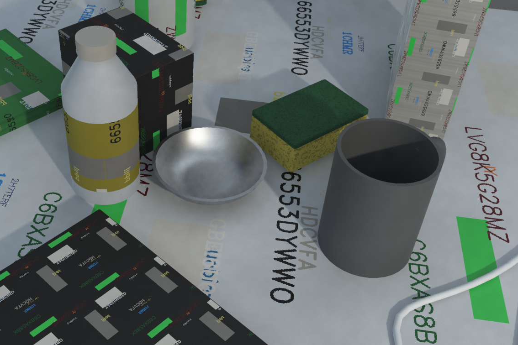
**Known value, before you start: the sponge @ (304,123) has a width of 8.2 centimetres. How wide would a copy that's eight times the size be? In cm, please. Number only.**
65.6

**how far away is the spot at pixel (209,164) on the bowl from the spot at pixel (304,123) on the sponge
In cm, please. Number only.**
11.3

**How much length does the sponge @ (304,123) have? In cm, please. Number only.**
12.2

